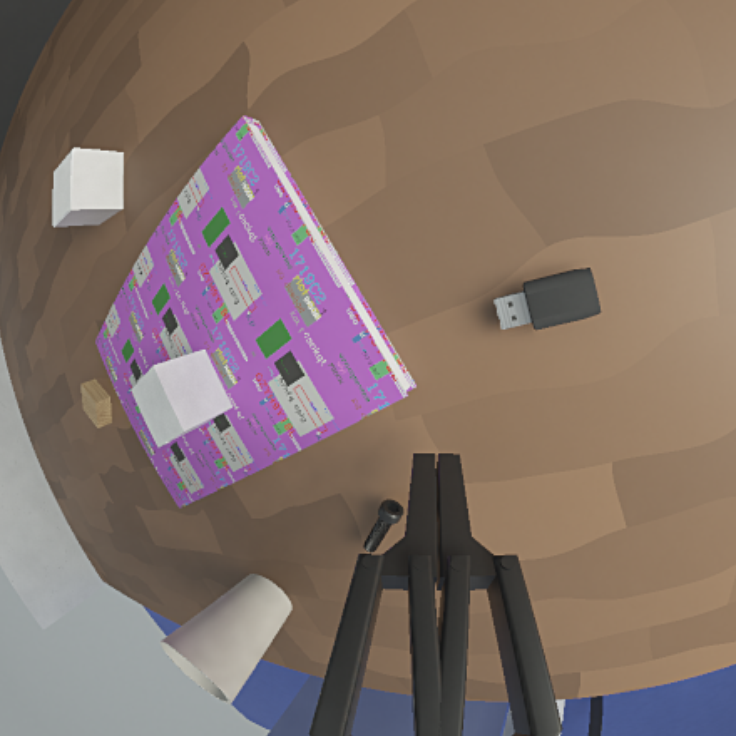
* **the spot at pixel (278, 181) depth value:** 15 cm
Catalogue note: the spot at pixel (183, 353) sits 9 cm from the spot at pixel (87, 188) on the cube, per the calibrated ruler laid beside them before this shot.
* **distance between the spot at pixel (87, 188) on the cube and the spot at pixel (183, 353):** 9 cm
